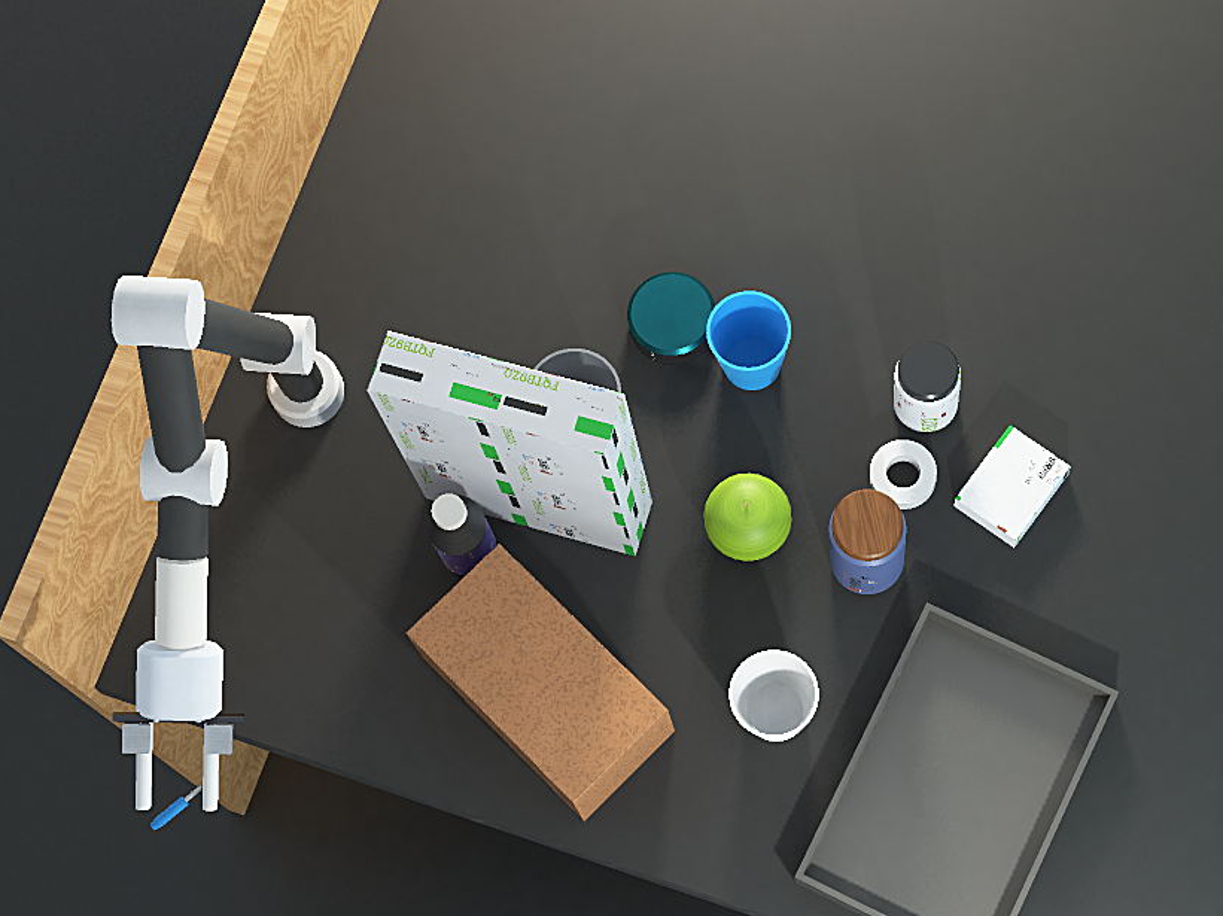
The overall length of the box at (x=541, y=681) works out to 0.8 ft.
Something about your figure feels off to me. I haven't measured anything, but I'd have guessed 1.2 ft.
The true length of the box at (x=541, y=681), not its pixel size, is 0.8 ft.
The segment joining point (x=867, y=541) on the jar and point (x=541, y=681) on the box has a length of 1 ft.
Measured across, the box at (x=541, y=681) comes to 0.4 ft.
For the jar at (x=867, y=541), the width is 0.2 ft.
